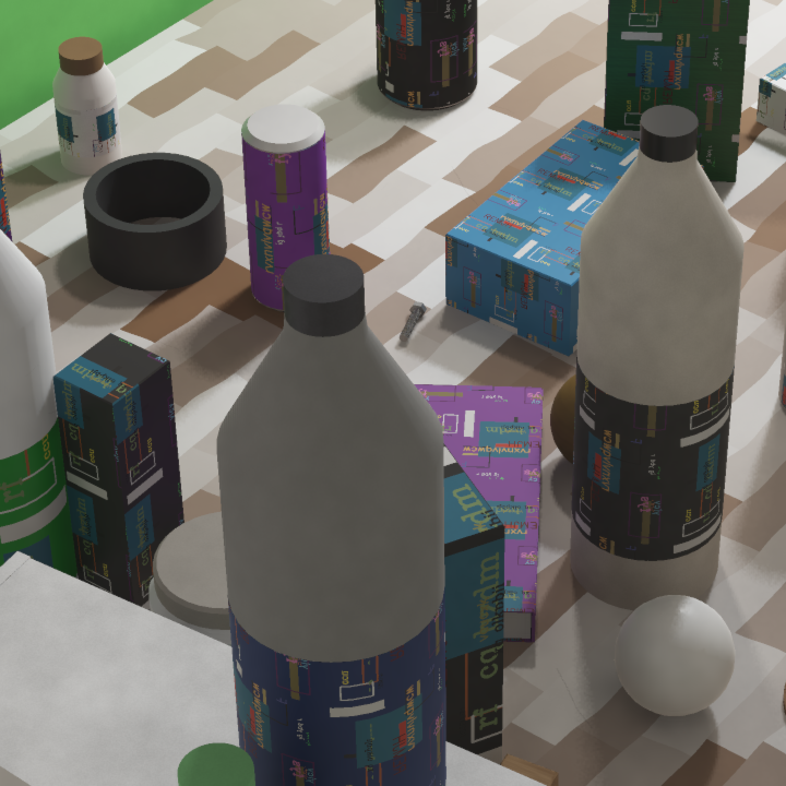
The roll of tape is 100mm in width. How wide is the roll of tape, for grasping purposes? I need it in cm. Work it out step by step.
Actual size ~ 10.0 cm (from the question)
So the width is 10.0 cm.
